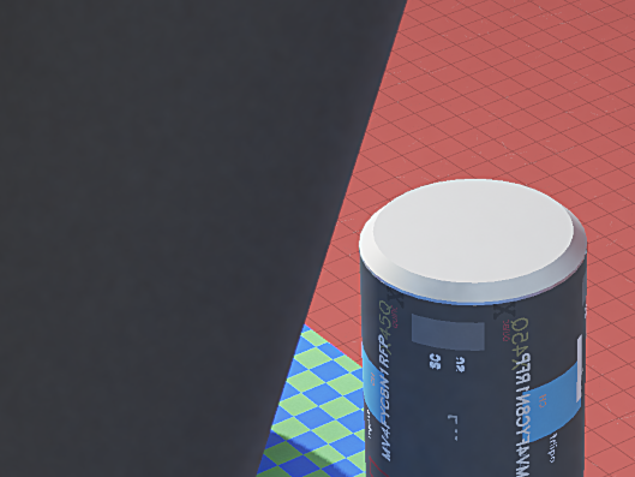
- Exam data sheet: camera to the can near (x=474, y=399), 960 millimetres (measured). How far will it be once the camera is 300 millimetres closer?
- That comes to 660 millimetres.
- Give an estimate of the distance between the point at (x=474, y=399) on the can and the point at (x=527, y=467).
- I get 31 millimetres.
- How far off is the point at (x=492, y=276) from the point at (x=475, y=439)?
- Straight line: 51 millimetres.
